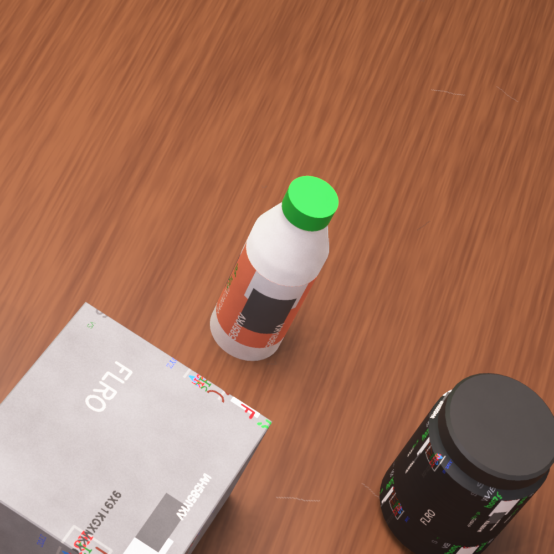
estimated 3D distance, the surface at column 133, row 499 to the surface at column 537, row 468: 22.7cm
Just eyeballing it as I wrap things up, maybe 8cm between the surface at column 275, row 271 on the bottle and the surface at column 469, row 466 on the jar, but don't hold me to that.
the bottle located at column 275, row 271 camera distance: 93.8cm
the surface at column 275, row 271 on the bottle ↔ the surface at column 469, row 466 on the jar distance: 16cm
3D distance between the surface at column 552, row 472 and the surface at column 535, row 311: 12.7cm
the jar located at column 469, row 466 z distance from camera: 88.7cm
